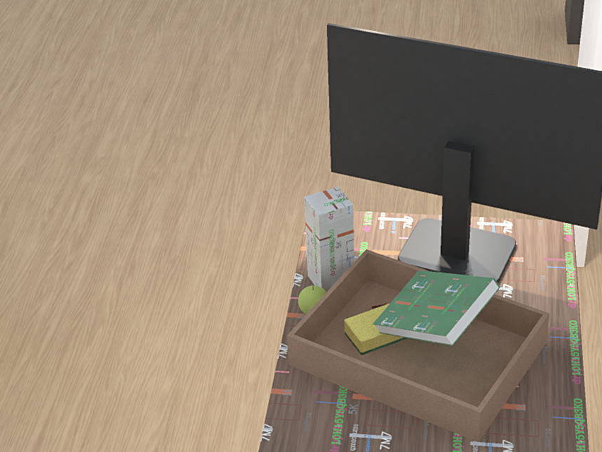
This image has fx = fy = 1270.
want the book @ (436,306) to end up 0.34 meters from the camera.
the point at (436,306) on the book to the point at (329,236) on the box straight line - 0.29 meters
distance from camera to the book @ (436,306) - 2.33 meters
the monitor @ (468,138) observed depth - 2.49 meters
